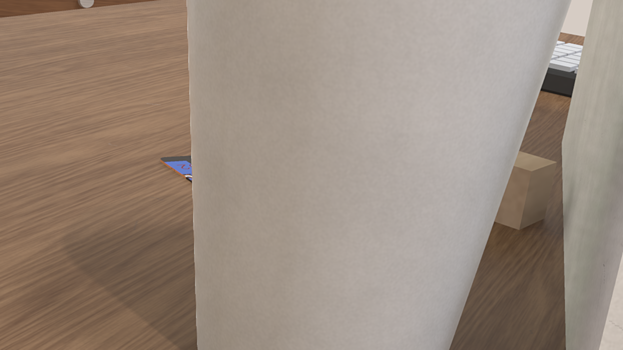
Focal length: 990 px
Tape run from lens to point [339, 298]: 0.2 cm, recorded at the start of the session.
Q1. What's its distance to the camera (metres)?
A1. 0.2 cm can't be right. It looks like about 0.195 m.

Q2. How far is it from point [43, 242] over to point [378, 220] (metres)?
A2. 0.125 m.

